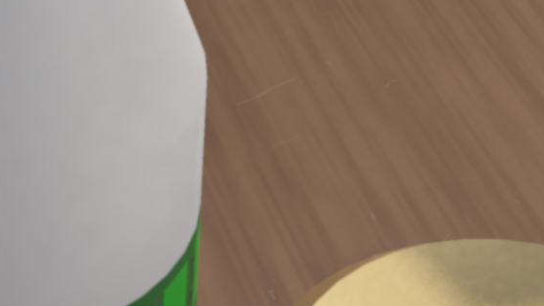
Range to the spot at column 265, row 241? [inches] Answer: Approximately 15.5 in.
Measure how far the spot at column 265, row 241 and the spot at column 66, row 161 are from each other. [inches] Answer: Approximately 8 in.
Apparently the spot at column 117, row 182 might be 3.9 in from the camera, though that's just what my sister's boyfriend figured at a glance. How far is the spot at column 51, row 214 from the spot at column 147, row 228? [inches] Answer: Approximately 0.7 in.
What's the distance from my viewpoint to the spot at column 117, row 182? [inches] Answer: Approximately 7.8 in.
